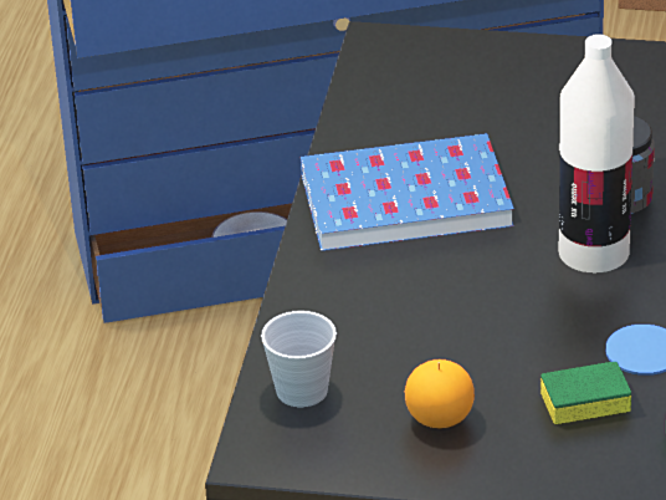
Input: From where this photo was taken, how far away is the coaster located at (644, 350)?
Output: 3.39m or so.
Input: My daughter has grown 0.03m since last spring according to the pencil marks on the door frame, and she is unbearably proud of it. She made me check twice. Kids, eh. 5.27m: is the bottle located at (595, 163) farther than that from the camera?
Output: nope
